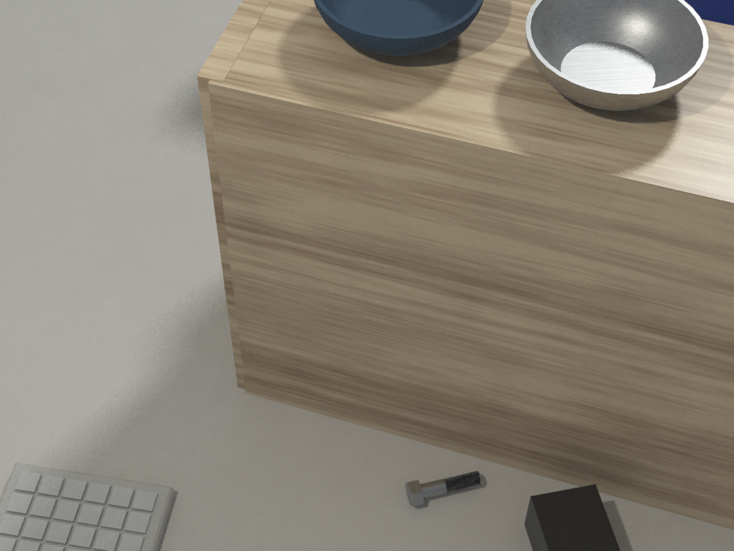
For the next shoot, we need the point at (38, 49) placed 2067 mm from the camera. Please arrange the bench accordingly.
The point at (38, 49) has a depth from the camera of 1319 mm.
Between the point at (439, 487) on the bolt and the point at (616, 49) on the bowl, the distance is 374 mm.
